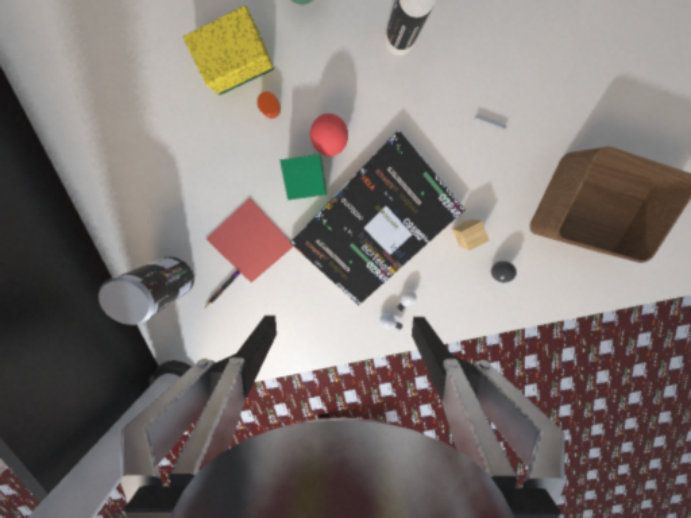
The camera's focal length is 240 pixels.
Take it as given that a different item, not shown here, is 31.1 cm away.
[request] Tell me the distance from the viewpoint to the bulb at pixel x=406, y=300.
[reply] 44.1 cm.
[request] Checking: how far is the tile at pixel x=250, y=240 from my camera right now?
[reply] 42.6 cm, roughly.
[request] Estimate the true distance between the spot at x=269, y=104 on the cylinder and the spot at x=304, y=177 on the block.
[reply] I'd say 11.9 cm.
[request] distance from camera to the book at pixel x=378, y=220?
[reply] Looks like 40.6 cm.
